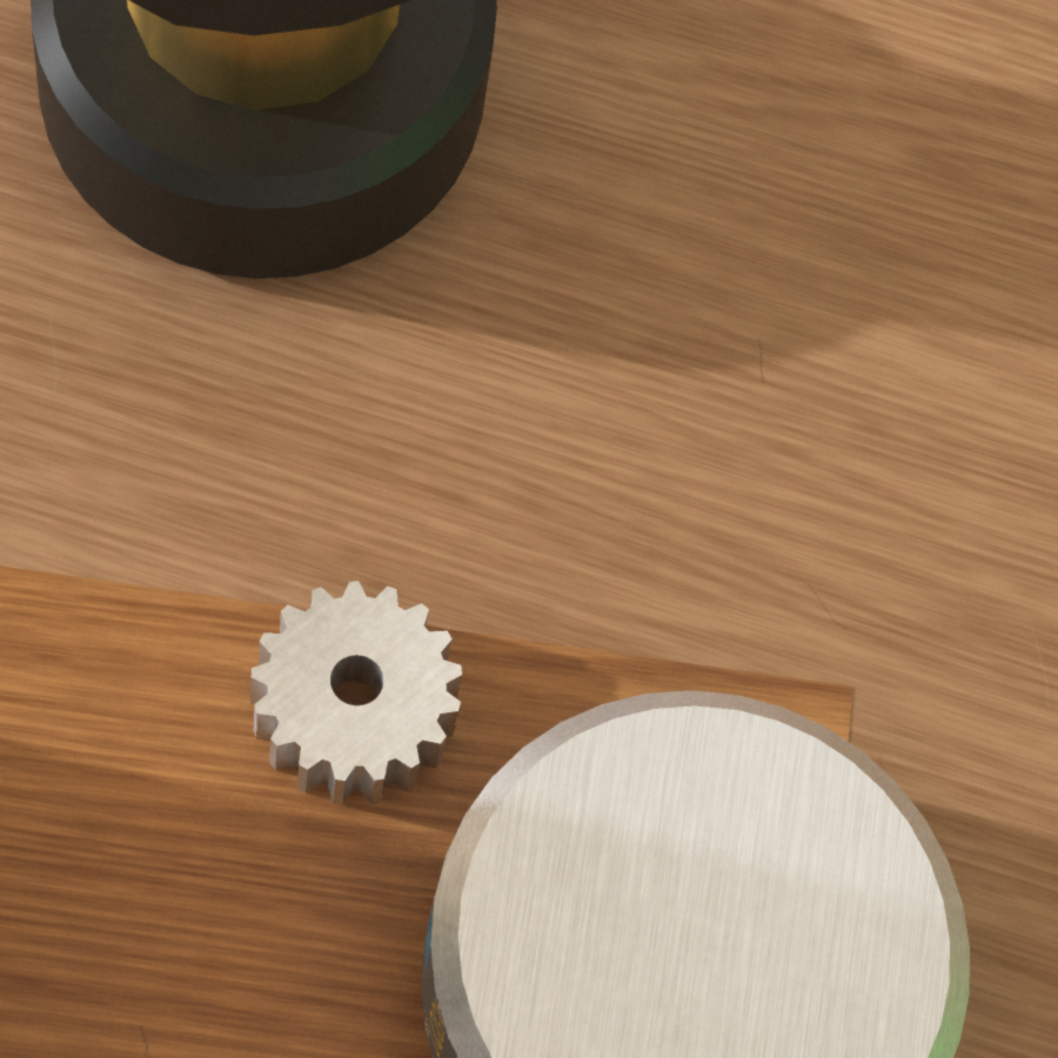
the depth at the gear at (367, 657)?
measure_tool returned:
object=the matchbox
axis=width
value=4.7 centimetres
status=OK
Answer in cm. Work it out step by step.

True size ≈ 3.5 cm
Edge pixels: (250, 692), (457, 692)
Apparent size = 457 - 250 = 207 px
Focal length ≈ 3310 px
Depth = focal length * true size / apparent size = 3310 * 3.5 / 207 = 56.0 cm
